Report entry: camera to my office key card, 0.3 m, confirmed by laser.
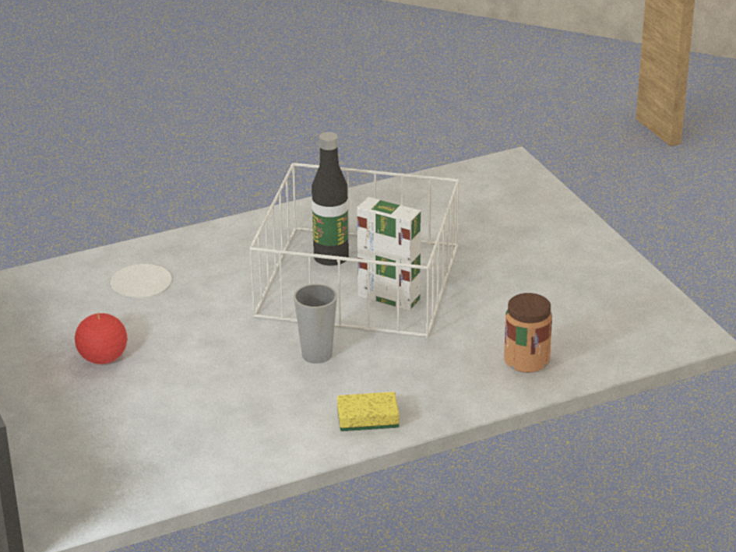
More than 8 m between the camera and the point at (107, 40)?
No
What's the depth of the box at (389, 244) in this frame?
~2.89 m
